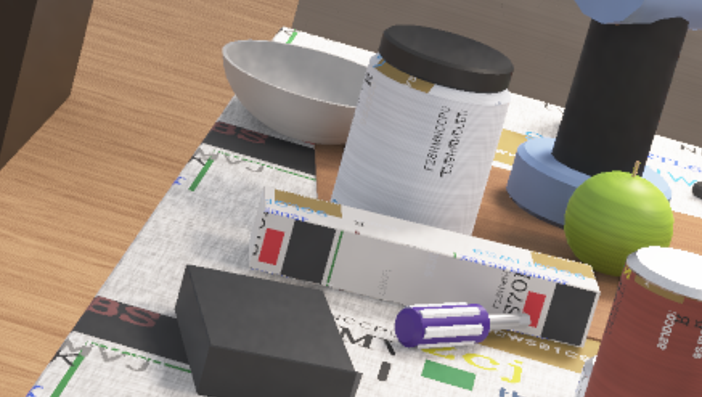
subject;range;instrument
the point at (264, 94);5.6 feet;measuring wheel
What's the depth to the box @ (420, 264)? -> 4.9 feet.
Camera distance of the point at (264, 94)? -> 5.6 feet.
